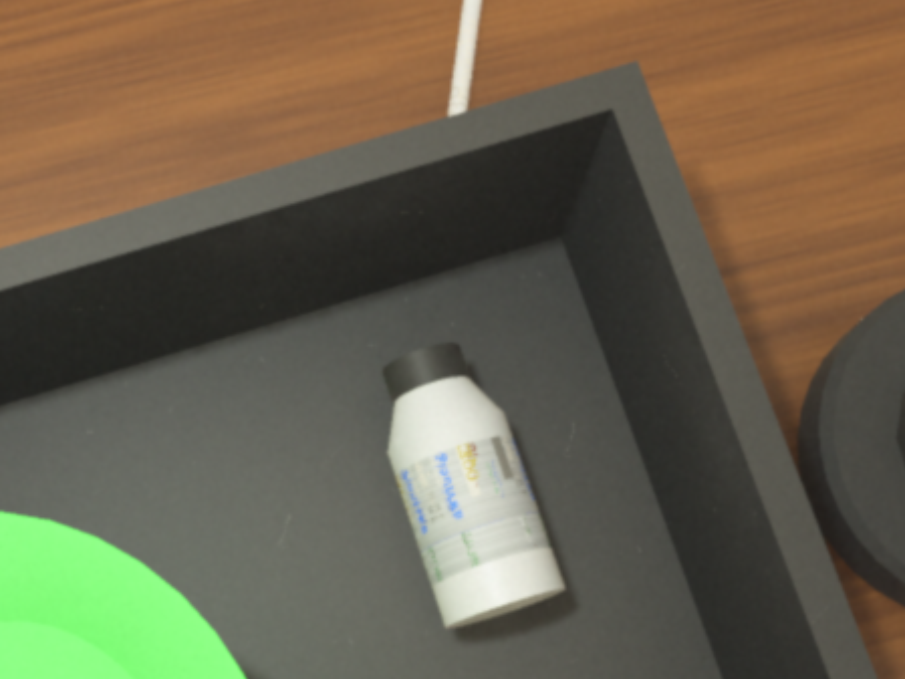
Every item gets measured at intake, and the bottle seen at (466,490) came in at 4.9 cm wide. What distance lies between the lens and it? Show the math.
Real size = 4.9 cm (given)
Opposite edges: (403, 500), (520, 462)
Size in the image = √((520 - 403)² + (500 - 462)²) = 123 px
Focal length ≈ 1520 px
Distance = focal length · real size / size in the image = 1520 · 4.9 / 123 = 60.6 cm
